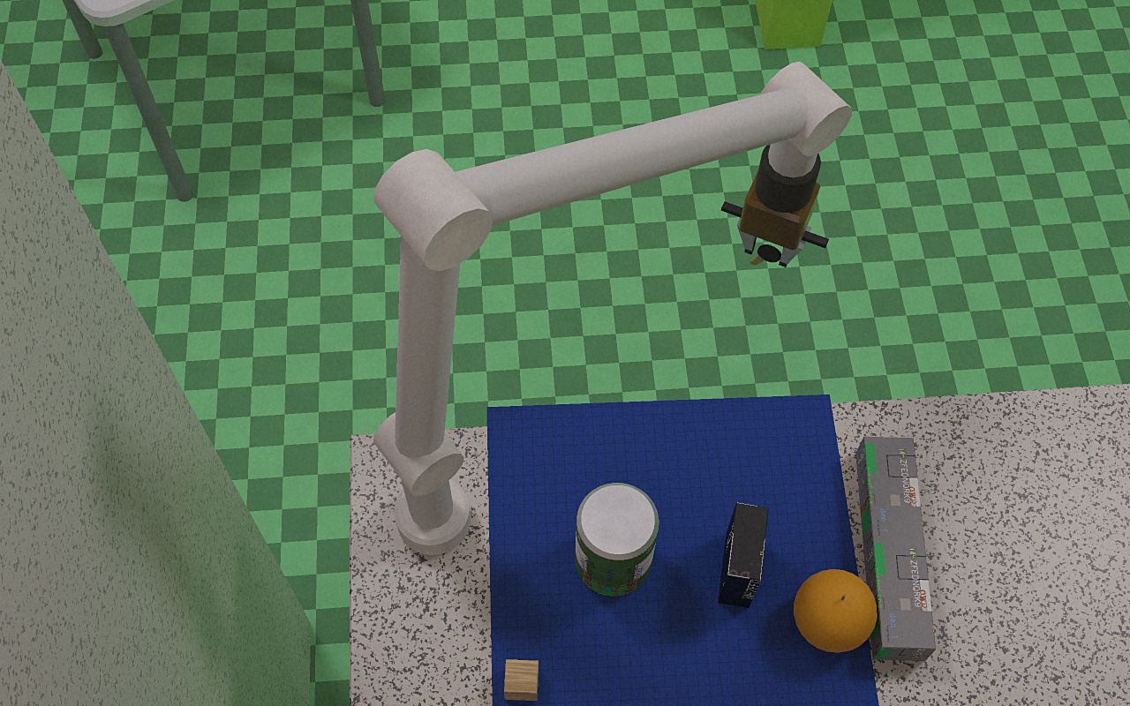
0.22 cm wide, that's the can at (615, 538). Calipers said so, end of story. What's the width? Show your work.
0.22 cm can't be right, so I'll go by the picture.
Depth ≈ 116.4 cm
Edges: (575, 537), (655, 541)
Apparent span = √((655 − 575)² + (541 − 537)²) = 80 px
Focal length ≈ 1310 px
Physical span = depth × apparent span / focal length = 116.4 × 80 / 1310 = 7.1 cm
